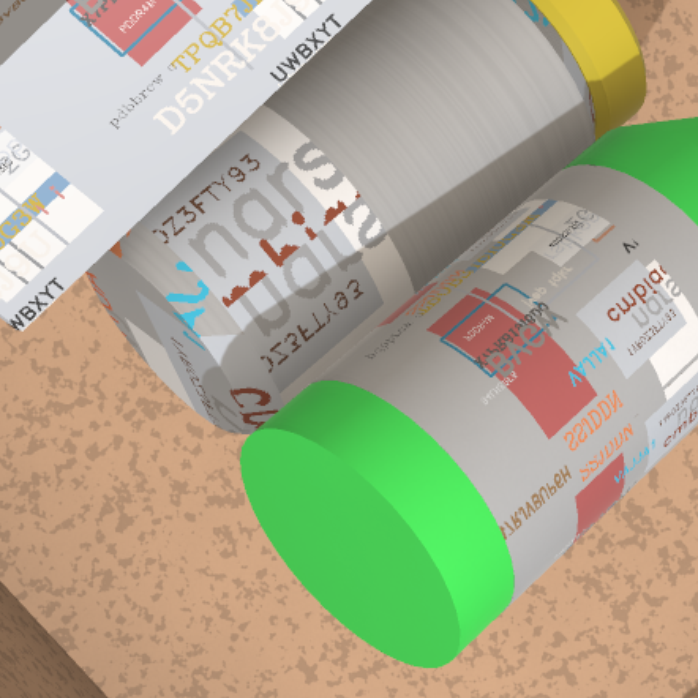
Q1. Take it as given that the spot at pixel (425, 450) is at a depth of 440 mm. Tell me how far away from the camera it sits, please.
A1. That's given as 440 mm.

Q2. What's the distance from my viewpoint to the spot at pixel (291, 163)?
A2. 475 mm from the camera.

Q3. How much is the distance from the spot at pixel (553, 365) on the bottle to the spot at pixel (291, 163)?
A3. It comes to 61 mm.

